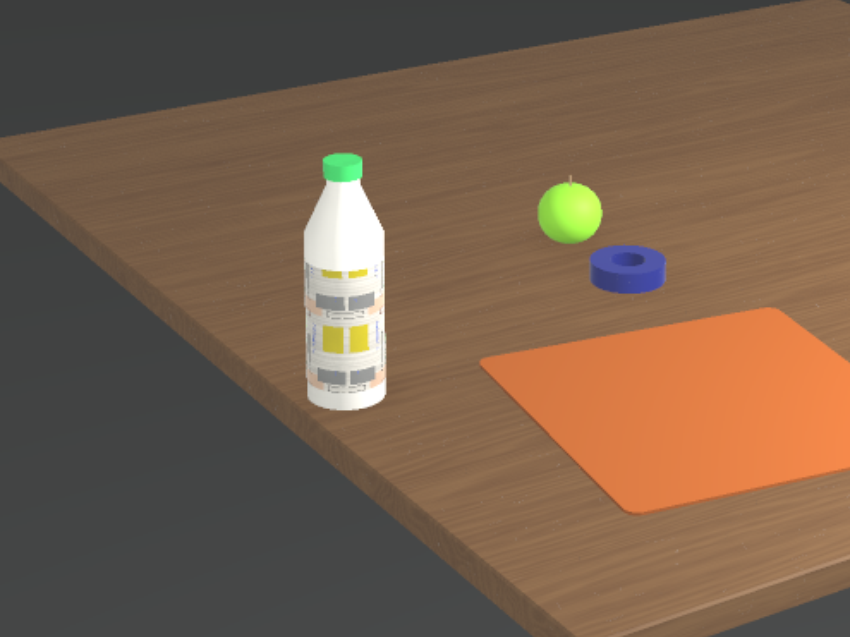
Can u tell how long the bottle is I'd say 0.7 feet.
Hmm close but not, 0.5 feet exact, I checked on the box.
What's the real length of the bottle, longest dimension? Based on your figure, 0.5 feet.
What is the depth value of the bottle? The depth is 4.5 feet.
